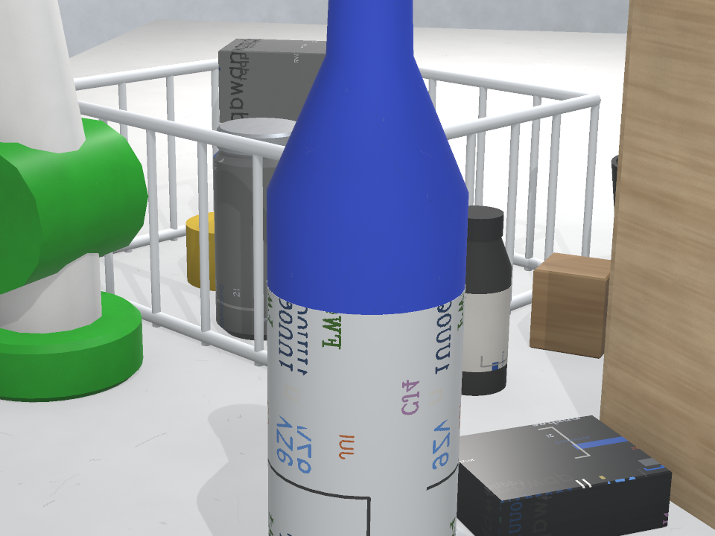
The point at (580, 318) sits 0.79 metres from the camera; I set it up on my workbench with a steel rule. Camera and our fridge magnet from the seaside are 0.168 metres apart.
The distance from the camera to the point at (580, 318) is 0.79 metres.
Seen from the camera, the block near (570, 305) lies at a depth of 0.79 metres.
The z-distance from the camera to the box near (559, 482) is 0.581 metres.
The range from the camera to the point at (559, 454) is 0.607 metres.
